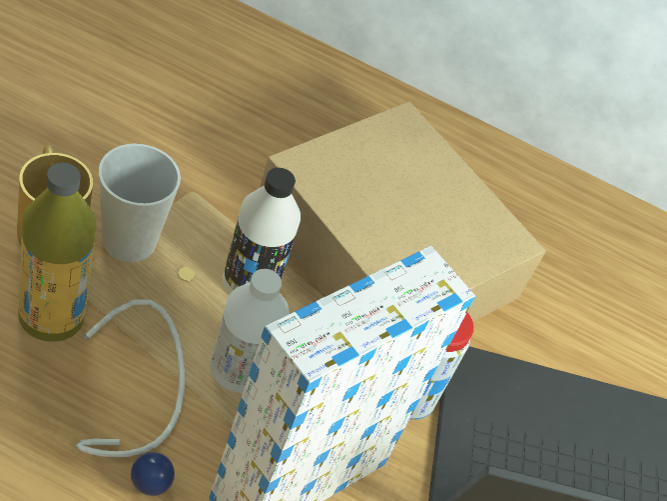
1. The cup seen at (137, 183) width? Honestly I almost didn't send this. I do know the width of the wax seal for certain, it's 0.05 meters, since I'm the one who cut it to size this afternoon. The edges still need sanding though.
Approximately 0.08 meters
